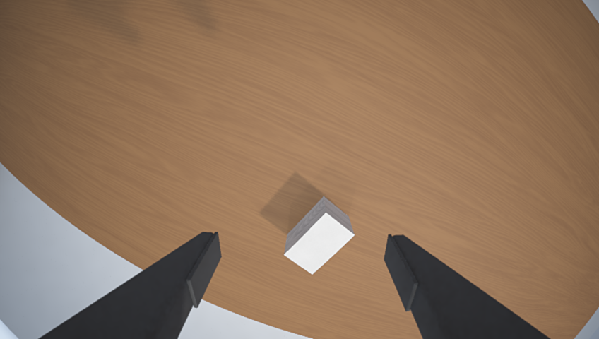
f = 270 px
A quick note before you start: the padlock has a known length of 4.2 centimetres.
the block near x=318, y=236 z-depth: 21.2 centimetres
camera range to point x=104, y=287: 129.5 centimetres
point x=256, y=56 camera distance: 21.1 centimetres
